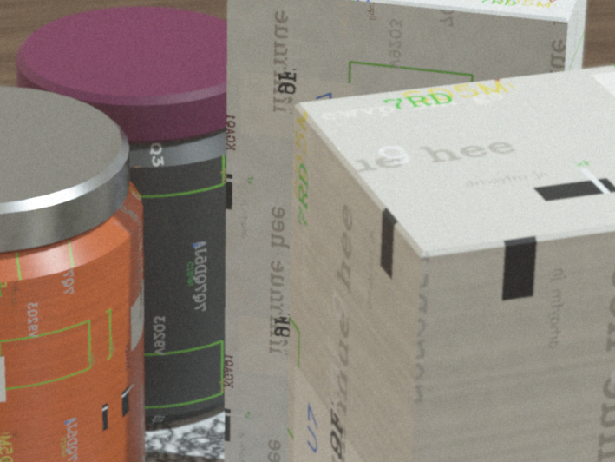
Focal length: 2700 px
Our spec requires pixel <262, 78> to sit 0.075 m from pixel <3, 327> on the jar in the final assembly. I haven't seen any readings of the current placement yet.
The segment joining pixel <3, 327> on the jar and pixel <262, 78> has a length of 0.094 m.
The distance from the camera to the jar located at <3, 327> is 0.709 m.
